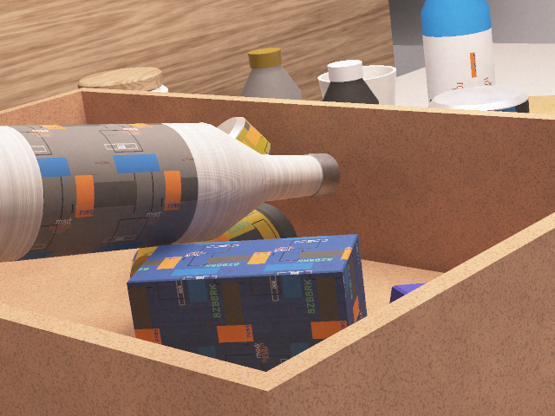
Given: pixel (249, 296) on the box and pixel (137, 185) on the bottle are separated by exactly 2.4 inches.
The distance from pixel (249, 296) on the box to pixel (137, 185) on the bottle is 2.4 inches.
